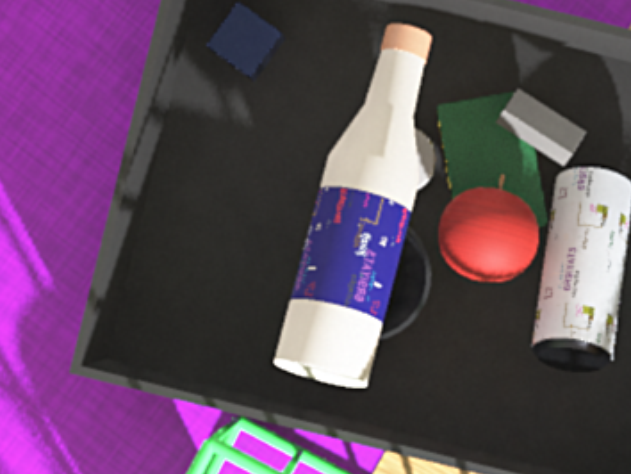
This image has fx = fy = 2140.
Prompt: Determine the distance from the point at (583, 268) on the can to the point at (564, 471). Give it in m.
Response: 0.16

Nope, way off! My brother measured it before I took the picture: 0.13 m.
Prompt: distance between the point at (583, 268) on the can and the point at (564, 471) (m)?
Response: 0.13

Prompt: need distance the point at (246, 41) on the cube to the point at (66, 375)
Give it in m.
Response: 0.21

